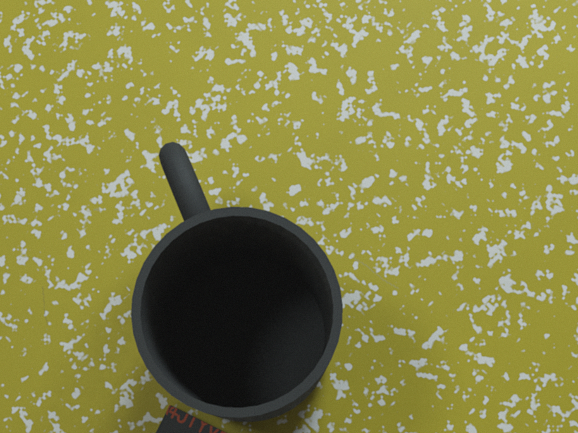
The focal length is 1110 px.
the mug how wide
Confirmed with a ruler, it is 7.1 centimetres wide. 7.1 centimetres
